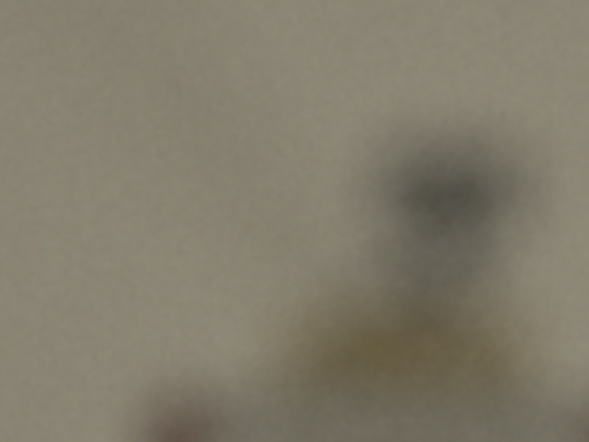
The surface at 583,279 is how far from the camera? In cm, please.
About 14.9 centimetres.
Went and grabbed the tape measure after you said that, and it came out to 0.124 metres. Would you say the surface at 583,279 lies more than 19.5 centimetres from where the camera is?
Nope.
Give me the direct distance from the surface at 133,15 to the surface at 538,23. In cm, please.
About 4.2 centimetres.
